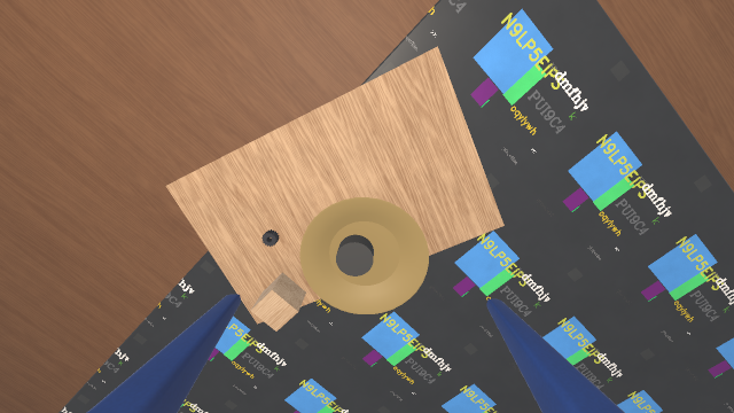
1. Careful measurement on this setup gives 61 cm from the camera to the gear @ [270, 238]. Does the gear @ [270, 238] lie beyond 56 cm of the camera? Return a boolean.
true
